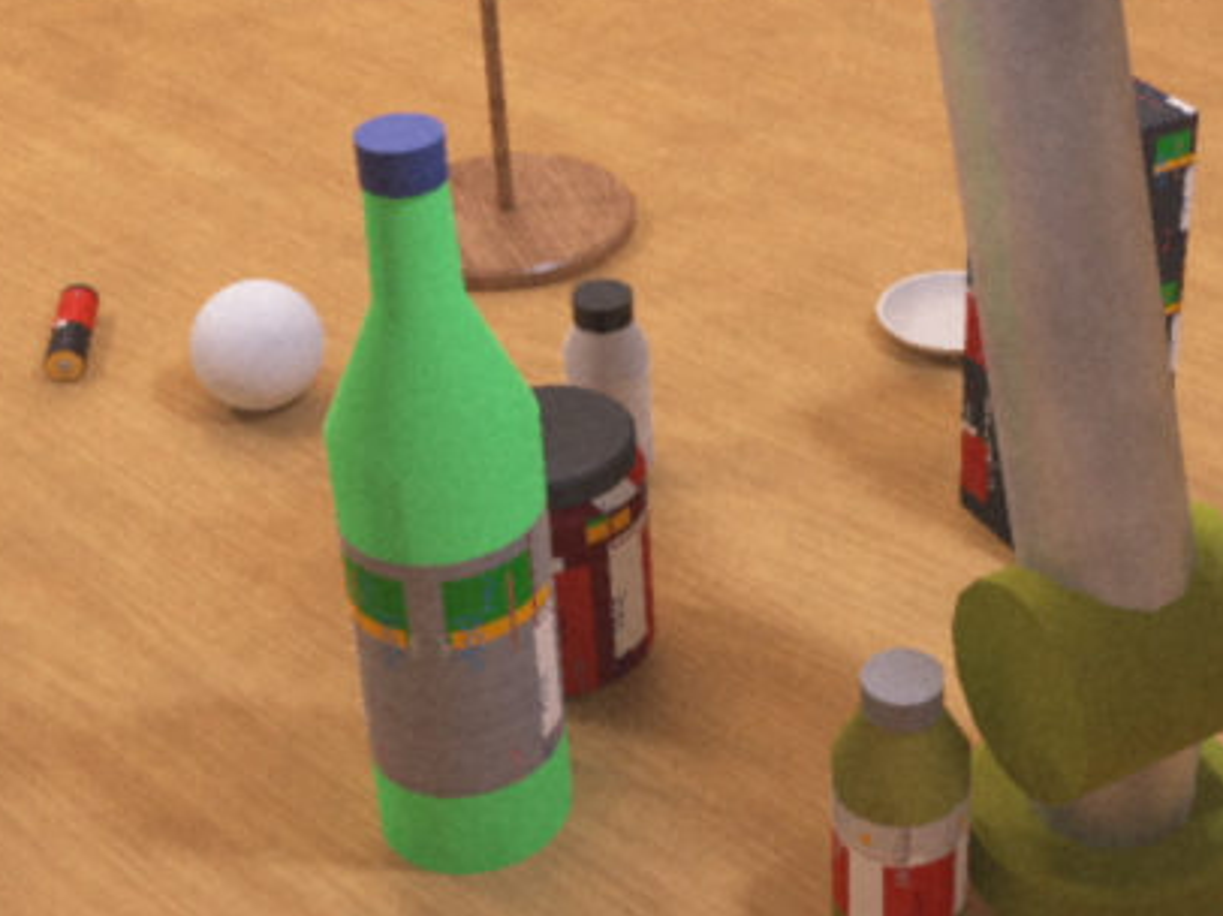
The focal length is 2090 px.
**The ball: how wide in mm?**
64 mm

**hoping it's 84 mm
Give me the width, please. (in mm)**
64 mm

